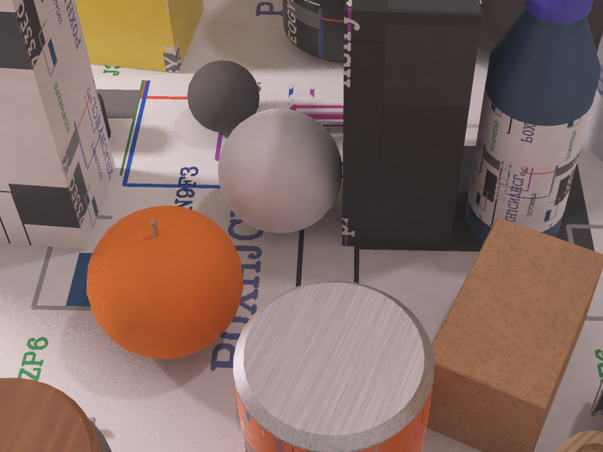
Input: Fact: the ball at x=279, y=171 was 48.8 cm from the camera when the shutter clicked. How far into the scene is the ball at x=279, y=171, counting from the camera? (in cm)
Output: 48.8 cm
